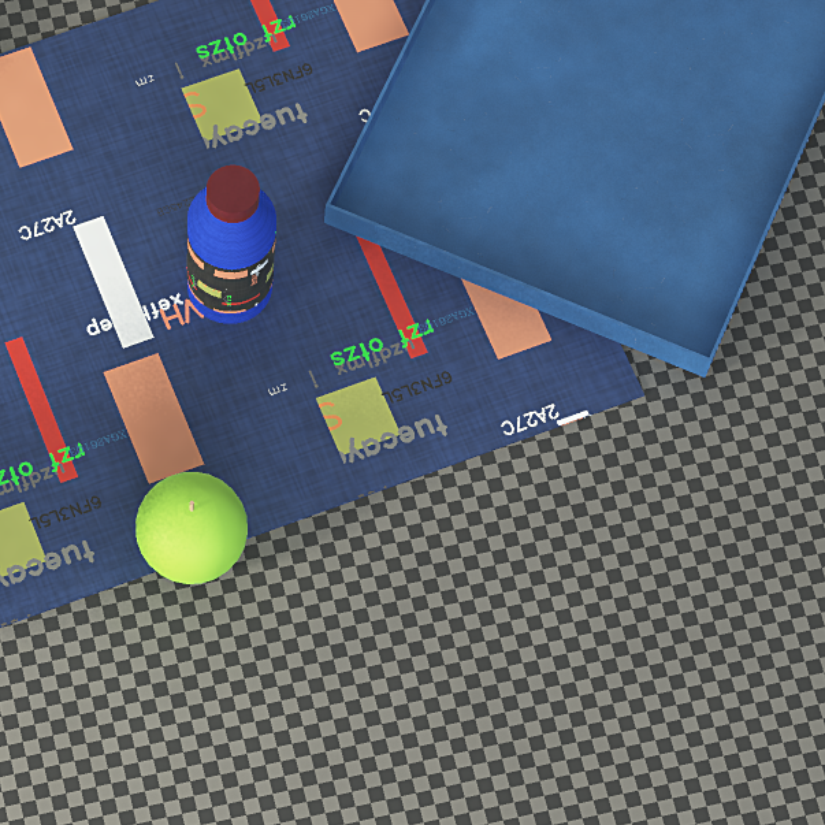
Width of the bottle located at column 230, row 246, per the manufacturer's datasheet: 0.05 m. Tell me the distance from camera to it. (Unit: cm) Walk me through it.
Physical size ~ 5.0 cm (your figure)
Opposite edges: (188, 244), (274, 244)
Size in pixels = 274 - 188 = 86 px
Focal length ~ 3140 px
Distance from the camera = focal length * physical size / size in pixels = 3140 * 5.0 / 86 = 182.6 cm
